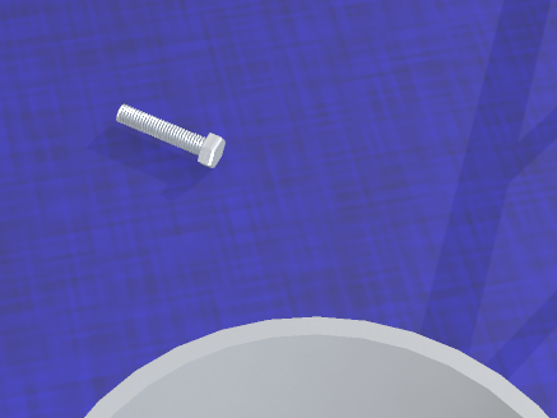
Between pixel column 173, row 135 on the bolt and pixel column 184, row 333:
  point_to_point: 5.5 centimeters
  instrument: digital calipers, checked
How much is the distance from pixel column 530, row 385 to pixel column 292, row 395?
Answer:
Straight line: 10.9 centimeters.
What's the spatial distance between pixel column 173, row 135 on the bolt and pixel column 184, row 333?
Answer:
No need to estimate: it's 5.5 centimeters.
